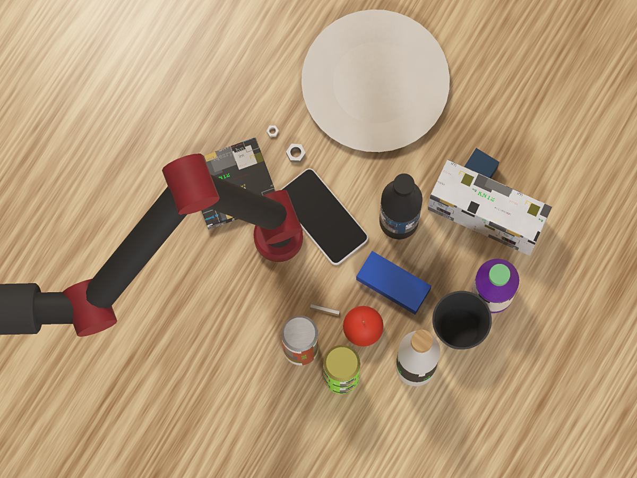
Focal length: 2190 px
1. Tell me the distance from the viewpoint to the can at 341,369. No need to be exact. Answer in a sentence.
The range from the camera to the can at 341,369 is 3.1 meters.
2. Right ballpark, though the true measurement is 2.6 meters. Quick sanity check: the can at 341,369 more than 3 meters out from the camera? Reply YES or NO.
NO
